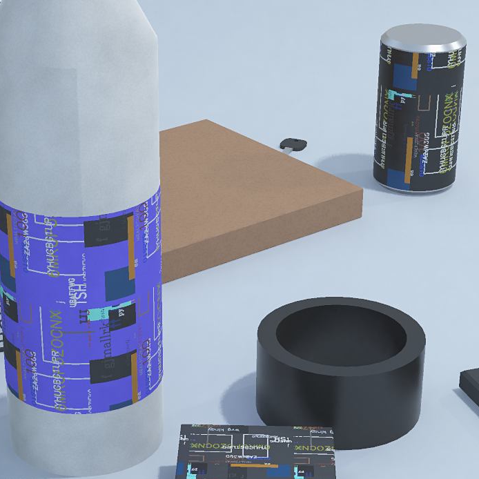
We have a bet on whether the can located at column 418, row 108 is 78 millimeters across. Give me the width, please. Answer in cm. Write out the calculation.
Depth ≈ 113.7 cm
Opposite edges: (377, 106), (460, 112)
Size in the image = √((460 - 377)² + (112 - 106)²) = 83 px
Focal length ≈ 1460 px
Actual size = depth × size in the image / focal length = 113.7 × 83 / 1460 = 6.5 cm
